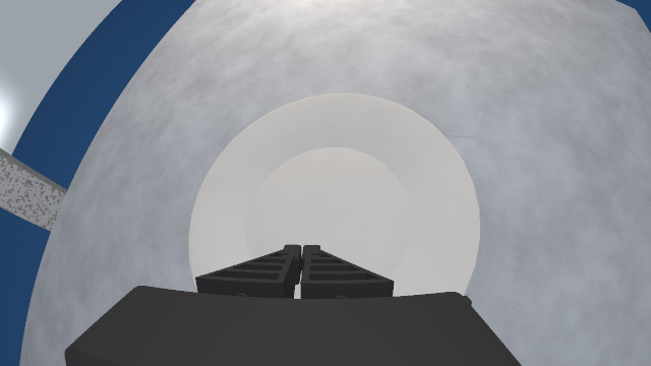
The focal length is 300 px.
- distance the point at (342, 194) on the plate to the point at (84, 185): 42.4 cm
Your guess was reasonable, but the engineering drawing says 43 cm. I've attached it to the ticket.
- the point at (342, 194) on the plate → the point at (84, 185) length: 43 cm
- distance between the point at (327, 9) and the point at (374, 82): 18.8 cm
